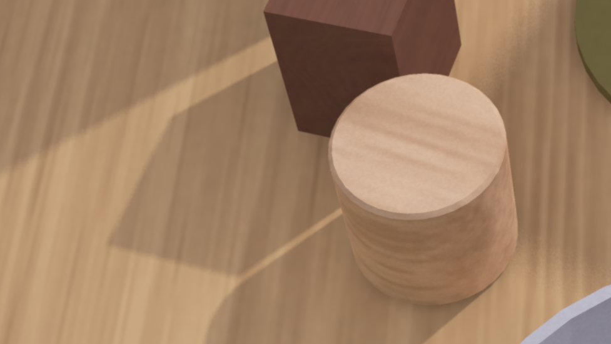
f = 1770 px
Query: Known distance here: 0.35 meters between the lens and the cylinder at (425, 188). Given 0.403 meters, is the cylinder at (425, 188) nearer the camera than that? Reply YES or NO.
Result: YES
